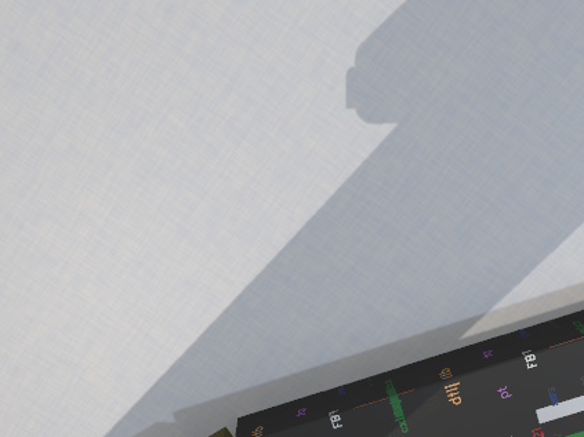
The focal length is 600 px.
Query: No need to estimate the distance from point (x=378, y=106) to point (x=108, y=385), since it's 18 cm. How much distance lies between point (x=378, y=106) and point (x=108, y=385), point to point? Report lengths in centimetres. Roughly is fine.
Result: 18 cm.
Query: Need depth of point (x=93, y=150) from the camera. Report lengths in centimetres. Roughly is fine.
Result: 26 cm.
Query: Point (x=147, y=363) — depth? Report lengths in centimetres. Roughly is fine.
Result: 28 cm.
